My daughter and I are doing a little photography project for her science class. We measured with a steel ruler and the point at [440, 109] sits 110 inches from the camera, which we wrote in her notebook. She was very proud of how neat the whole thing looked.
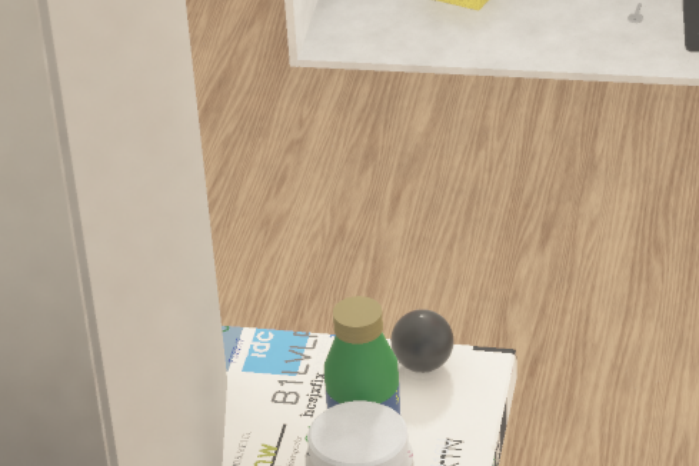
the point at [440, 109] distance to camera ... 110 inches.
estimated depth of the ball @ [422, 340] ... 51 inches.
